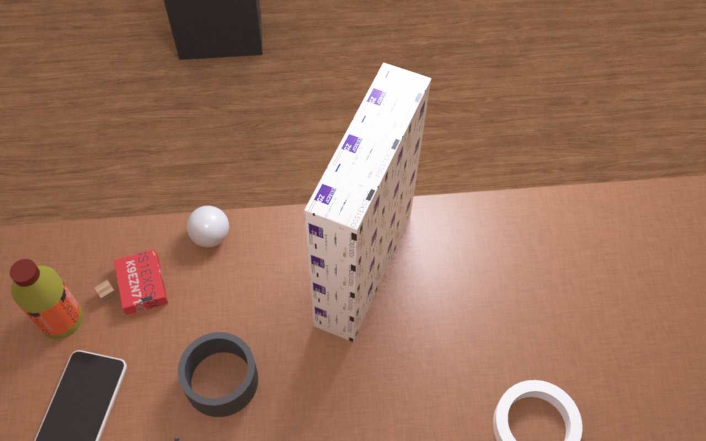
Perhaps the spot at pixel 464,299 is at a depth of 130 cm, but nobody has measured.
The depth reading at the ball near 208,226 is 102.9 cm.
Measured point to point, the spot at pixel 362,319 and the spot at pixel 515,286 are 21.6 cm apart.
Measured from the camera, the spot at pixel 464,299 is 103.7 cm away.
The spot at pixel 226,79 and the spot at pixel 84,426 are 158.8 cm apart.
